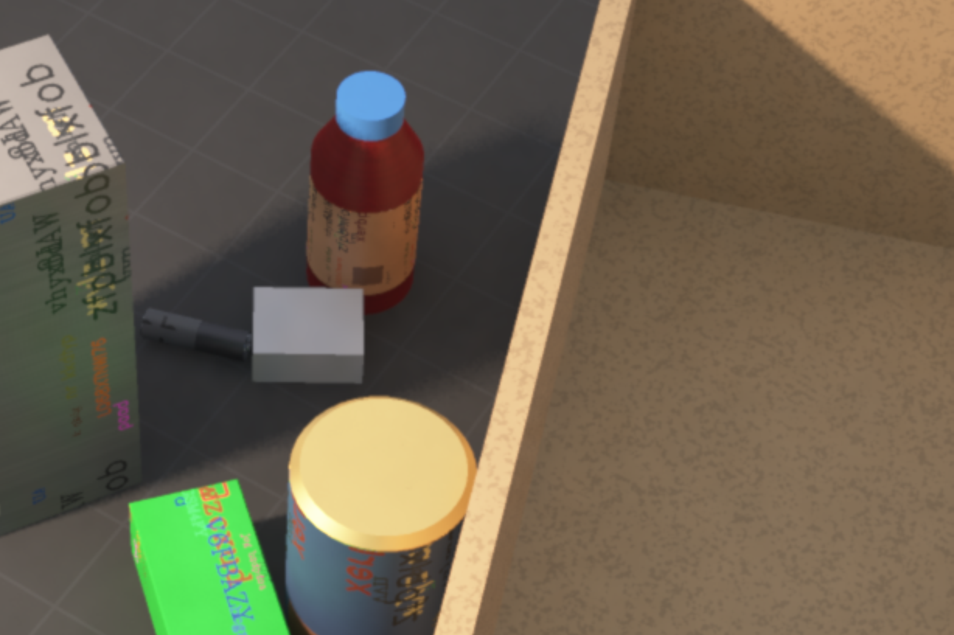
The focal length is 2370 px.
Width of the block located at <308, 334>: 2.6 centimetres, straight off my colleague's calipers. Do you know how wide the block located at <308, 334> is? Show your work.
Physical size ~ 2.6 cm (your figure)
Answer: 2.6 cm
